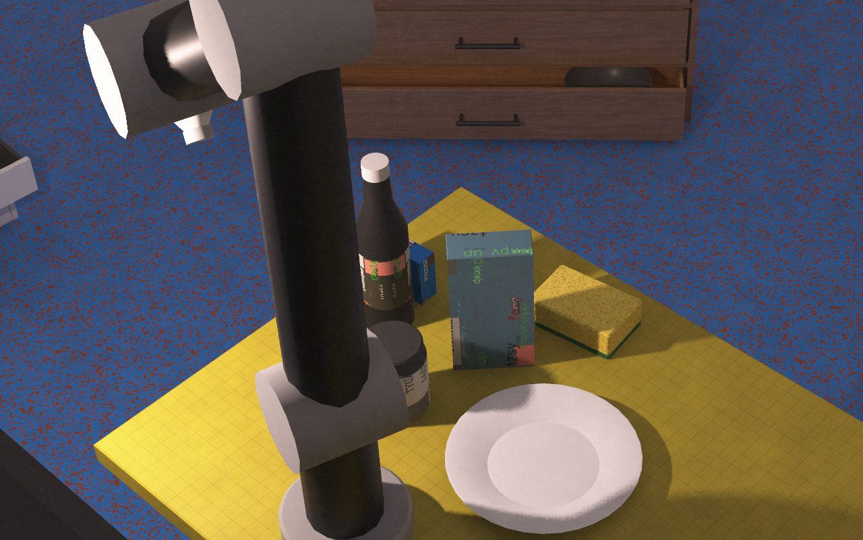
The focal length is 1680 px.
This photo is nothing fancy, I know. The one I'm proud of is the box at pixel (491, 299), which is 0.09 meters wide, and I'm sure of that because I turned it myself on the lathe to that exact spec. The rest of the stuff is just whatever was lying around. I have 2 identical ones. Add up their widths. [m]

0.18 meters

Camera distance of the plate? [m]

1.78 meters

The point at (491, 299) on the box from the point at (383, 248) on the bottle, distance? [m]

0.13 meters

